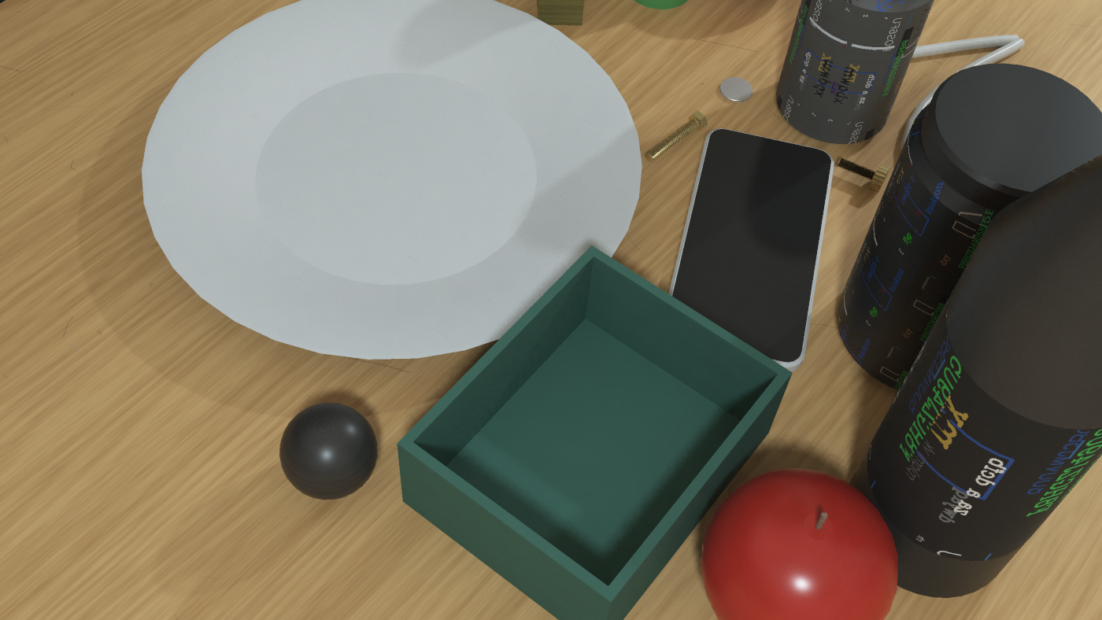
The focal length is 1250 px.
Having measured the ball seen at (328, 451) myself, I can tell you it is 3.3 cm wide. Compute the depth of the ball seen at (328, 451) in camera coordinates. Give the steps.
Real size ≈ 3.3 cm (as stated)
Edges: (279, 450), (377, 450)
Apparent size = 377 - 279 = 98 px
Distance from the camera = focal length · real size / apparent size = 1250 · 3.3 / 98 = 42.1 cm
